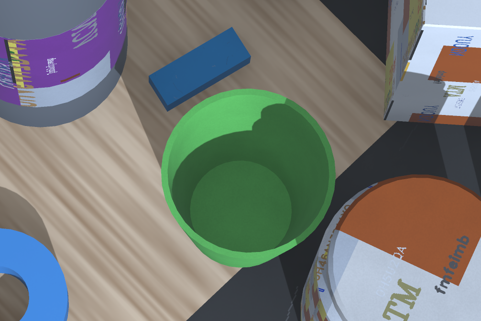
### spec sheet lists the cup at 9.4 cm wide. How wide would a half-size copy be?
4.7 cm

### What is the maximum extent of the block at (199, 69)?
5.9 cm

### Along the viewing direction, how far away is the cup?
130.8 cm

